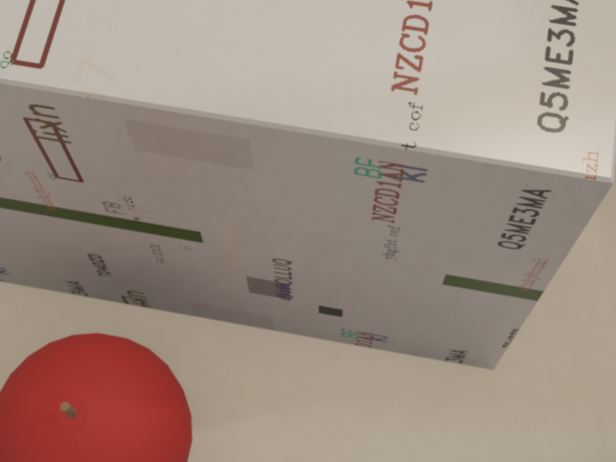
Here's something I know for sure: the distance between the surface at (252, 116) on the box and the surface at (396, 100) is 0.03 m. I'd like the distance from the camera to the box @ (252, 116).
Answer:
~0.217 m
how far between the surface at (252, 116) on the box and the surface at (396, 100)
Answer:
0.03 m
